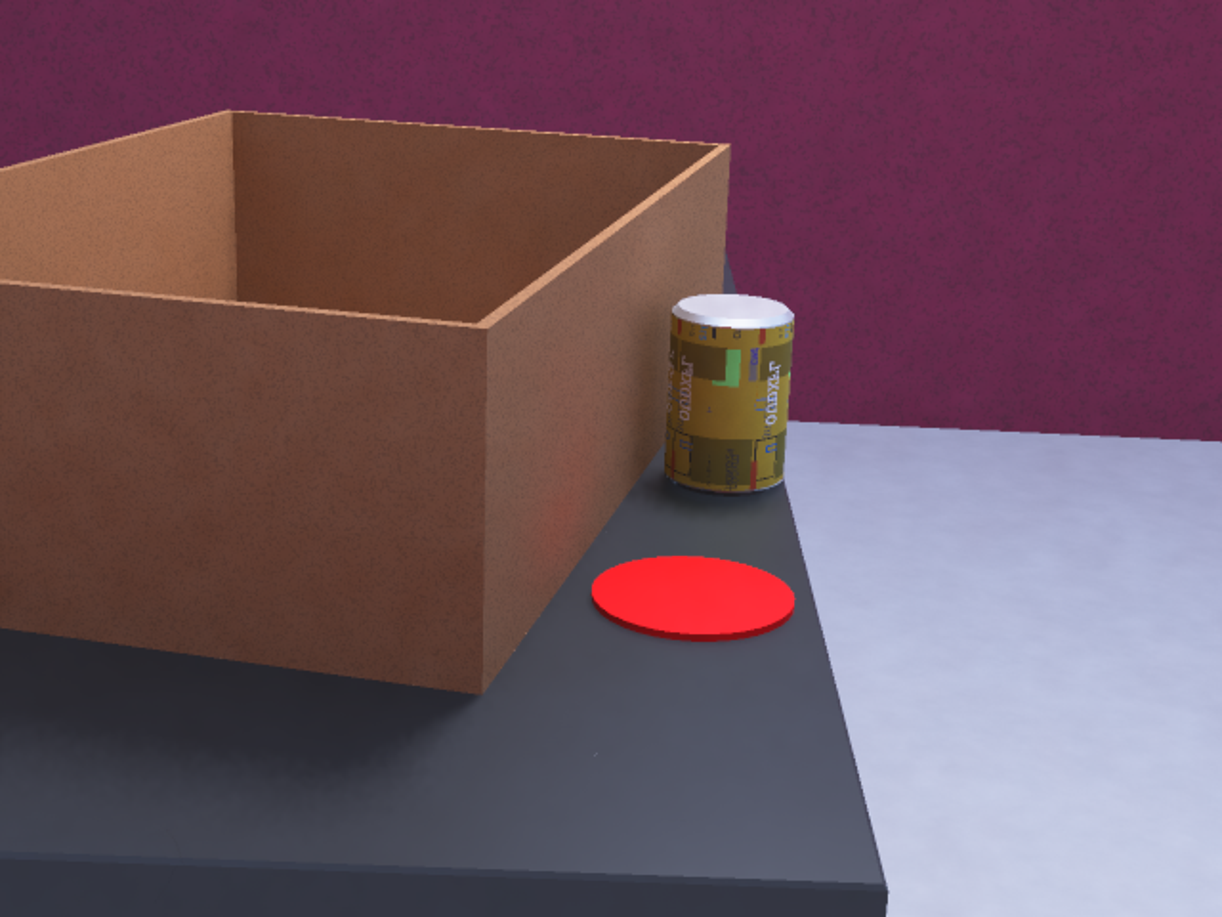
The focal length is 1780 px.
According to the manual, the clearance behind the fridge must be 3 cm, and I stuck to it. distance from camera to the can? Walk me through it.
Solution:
Physical size: about 12.2 cm
Opposite edges: (724, 496), (733, 295)
Size in the image = sqrt((733 - 724)^2 + (496 - 295)^2) = 201 px
Distance from the camera = focal length * physical size / size in the image = 1780 * 12.2 / 201 = 108.0 cm
